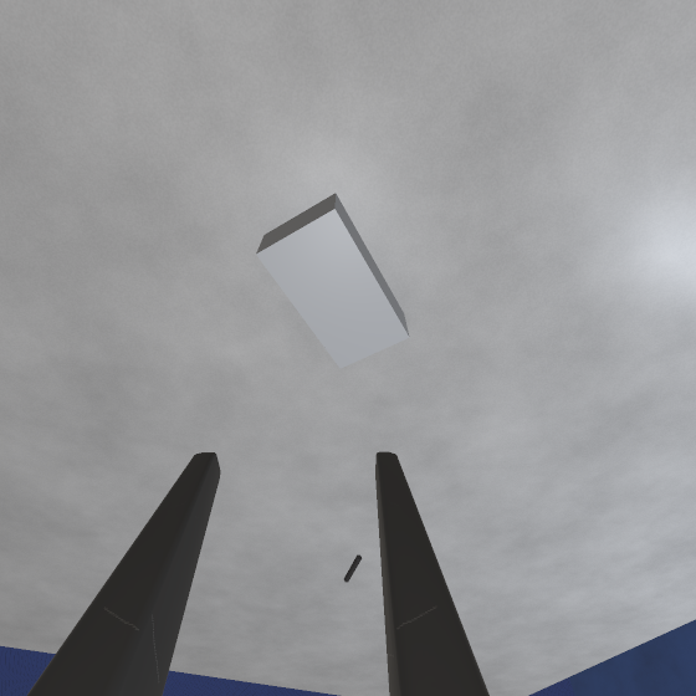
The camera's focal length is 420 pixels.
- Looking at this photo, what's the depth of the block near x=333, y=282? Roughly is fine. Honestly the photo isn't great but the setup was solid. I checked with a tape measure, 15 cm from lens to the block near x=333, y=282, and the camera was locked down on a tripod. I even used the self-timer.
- 15 cm
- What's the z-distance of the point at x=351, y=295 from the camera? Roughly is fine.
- around 15 cm
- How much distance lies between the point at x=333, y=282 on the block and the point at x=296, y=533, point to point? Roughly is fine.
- around 20 cm
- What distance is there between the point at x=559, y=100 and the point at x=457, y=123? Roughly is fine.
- around 3 cm
